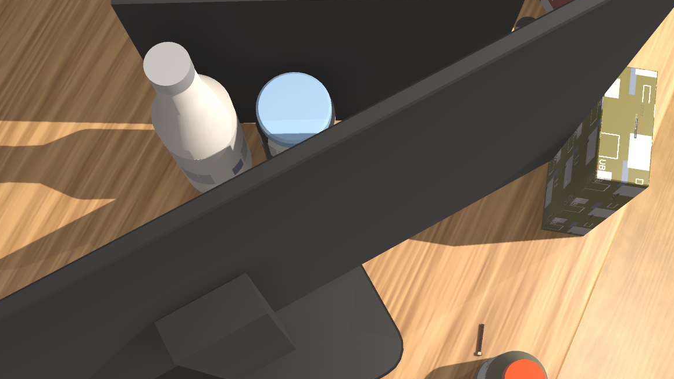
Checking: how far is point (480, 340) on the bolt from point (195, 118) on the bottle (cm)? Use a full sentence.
Measured in 3D, the distance from point (480, 340) on the bolt to point (195, 118) on the bottle is 30.8 cm.
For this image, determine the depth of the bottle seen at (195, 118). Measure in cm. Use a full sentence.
The depth at the bottle seen at (195, 118) is 61.9 cm.
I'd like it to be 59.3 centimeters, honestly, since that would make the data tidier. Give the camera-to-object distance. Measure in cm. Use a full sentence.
The bottle seen at (195, 118) has a depth from the camera of 61.9 cm.
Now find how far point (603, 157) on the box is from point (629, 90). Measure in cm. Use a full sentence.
In the real scene, point (603, 157) on the box and point (629, 90) are separated by 5.4 cm, point to point.
